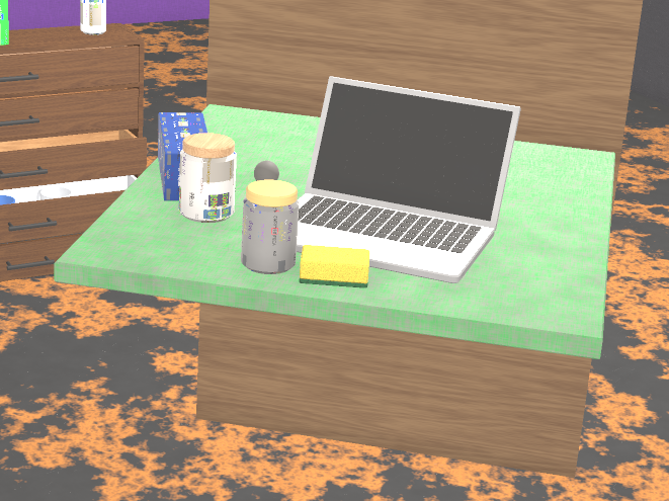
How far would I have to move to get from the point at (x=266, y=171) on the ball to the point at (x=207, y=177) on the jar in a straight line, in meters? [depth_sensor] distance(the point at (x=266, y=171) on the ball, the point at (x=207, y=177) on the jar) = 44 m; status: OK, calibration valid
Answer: That 44 m doesn't fit this picture. I'd estimate 0.18 m.
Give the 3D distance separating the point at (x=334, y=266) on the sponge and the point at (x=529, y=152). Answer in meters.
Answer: 0.7 m
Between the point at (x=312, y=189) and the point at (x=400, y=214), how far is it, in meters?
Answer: 0.15 m
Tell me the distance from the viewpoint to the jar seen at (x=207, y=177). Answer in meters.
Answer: 2.13 m
